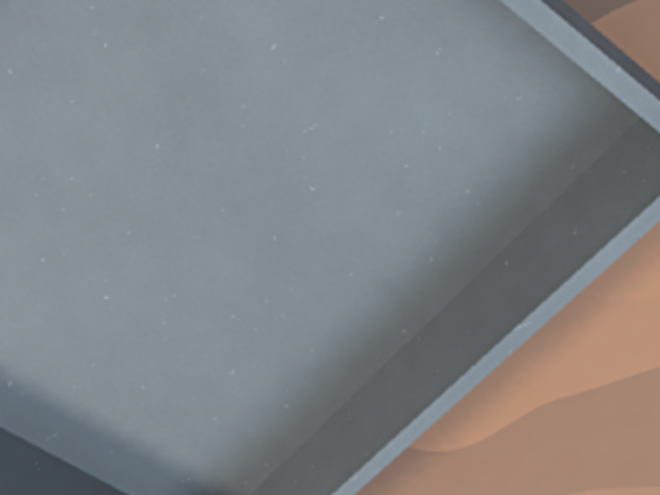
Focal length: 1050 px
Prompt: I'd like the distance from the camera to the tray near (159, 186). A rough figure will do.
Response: 25 cm

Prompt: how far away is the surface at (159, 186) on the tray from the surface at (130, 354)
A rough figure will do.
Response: 5 cm

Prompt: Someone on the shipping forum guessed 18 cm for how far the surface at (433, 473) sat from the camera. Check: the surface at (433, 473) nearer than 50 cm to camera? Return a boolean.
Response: true

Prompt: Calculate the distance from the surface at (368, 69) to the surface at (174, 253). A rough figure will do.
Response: 7 cm

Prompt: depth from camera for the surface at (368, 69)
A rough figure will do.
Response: 24 cm

